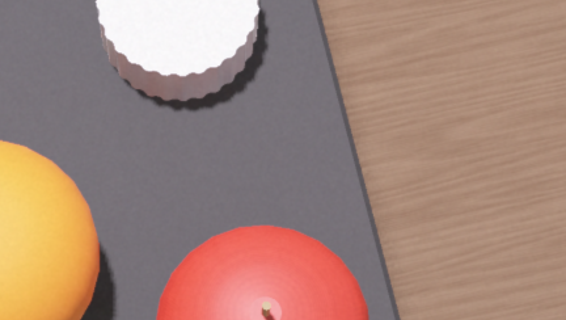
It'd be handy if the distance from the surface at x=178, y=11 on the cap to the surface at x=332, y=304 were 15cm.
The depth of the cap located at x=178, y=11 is 62cm.
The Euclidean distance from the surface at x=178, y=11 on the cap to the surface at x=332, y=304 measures 12cm.
